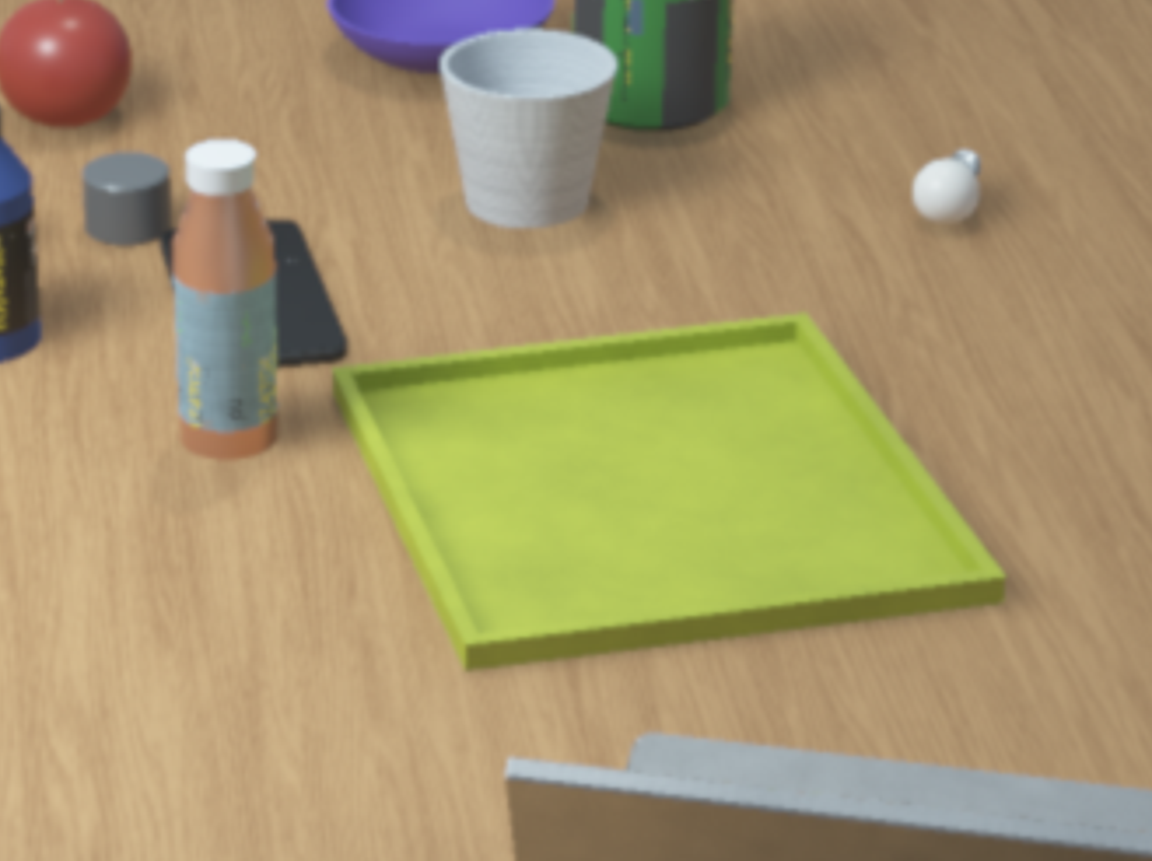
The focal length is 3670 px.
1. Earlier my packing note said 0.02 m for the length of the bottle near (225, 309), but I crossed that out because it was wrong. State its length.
About 0.15 m.
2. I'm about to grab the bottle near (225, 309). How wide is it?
About 0.04 m.
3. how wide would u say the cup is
About 0.08 m.
